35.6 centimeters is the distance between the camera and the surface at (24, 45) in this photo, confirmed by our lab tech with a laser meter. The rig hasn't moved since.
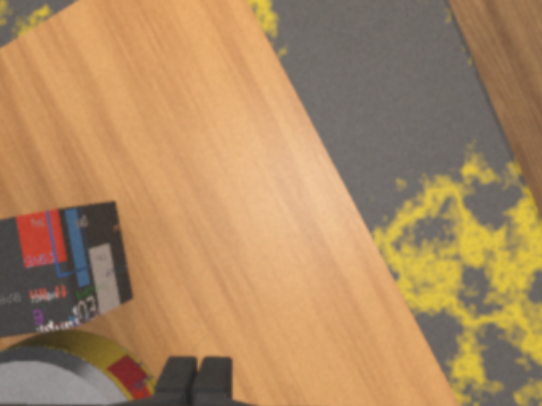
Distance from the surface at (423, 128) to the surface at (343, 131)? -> 3.7 centimeters
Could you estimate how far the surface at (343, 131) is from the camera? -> 32.9 centimeters
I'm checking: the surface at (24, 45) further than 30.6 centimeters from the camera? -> yes
